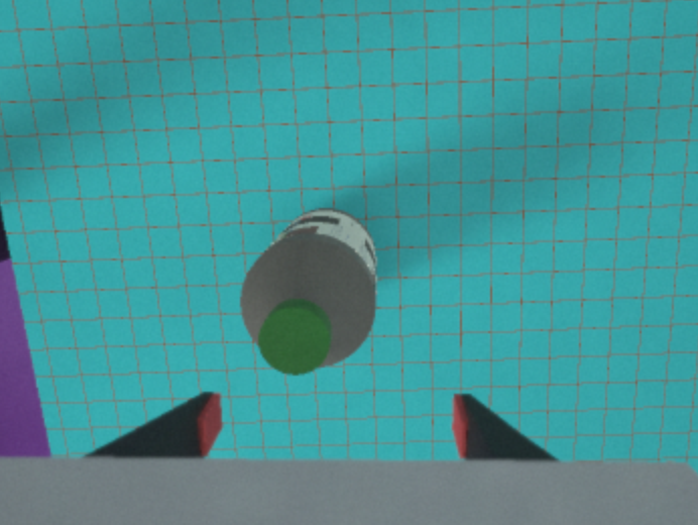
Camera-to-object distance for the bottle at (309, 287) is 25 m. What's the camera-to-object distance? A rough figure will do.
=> Roughly 25 cm. The 25 m figure must have the wrong number or unit.
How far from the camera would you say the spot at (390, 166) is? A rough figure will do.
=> approx. 38 cm
